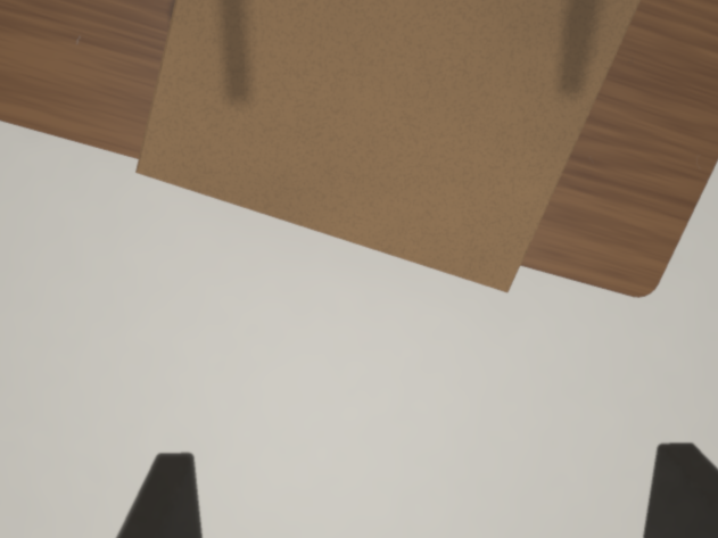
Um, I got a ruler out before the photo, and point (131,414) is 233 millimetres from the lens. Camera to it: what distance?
233 millimetres
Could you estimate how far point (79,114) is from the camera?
~195 millimetres
